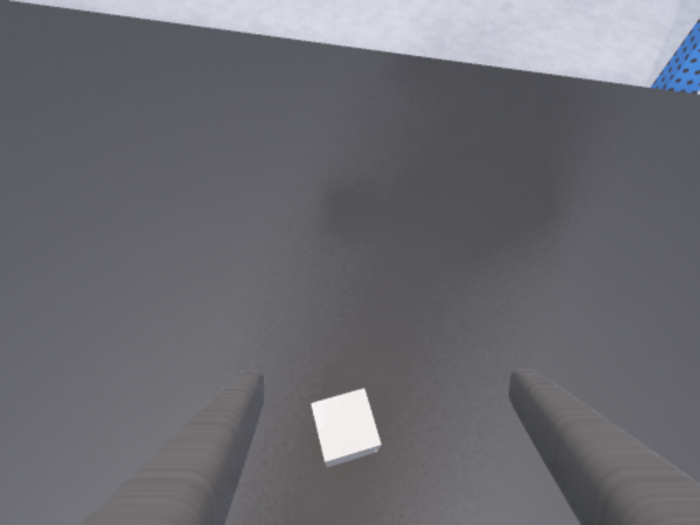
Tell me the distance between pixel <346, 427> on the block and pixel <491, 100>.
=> They're about 0.292 m apart.
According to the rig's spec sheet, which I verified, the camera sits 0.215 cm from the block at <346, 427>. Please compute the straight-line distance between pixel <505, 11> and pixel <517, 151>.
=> They're about 1.865 m apart.
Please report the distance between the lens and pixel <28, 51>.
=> Estimated at 0.396 m.
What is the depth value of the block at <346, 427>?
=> It looks closer to 0.215 m, so I'd double-check that 0.215 cm.
